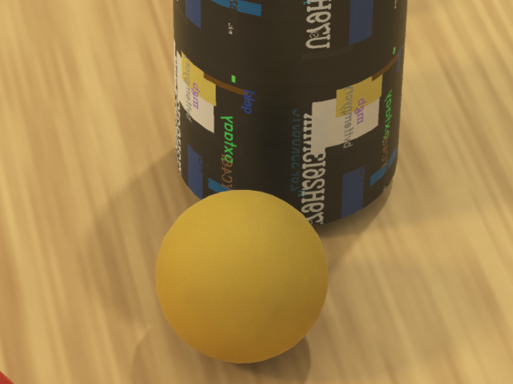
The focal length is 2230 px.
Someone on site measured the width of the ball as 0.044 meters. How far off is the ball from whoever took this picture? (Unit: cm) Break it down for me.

Real size ≈ 4.4 cm (as stated)
Opposite edges: (156, 276), (327, 276)
Apparent size = 327 - 156 = 171 px
Depth = focal length * real size / apparent size = 2230 * 4.4 / 171 = 57.4 cm
